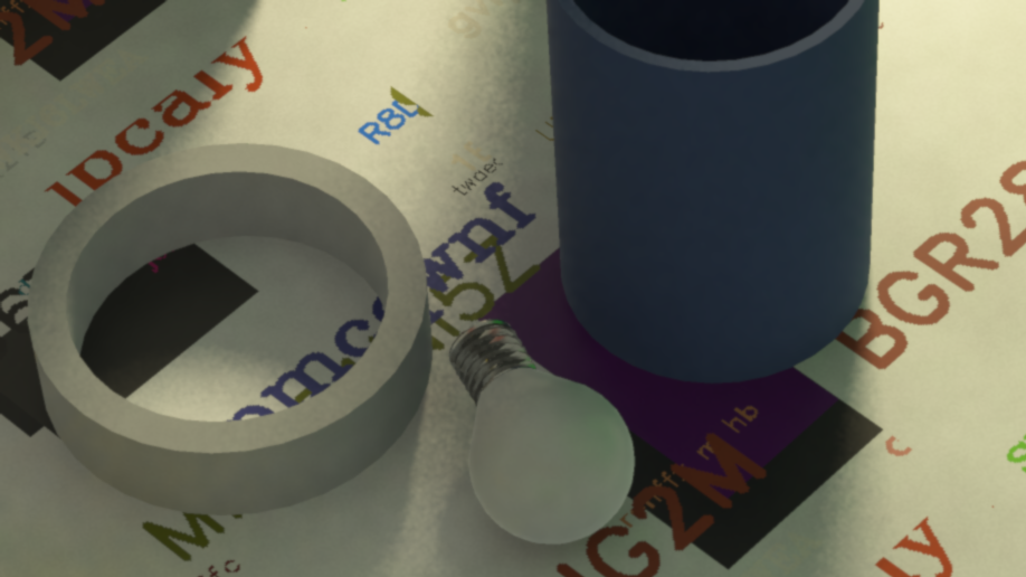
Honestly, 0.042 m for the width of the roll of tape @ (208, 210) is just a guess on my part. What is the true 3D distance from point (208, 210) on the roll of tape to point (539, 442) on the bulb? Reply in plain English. About 0.126 m, straight-line.
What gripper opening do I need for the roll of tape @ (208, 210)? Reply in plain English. Probably around 0.093 m.
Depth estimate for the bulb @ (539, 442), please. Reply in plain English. Roughly 0.96 m from the viewpoint.
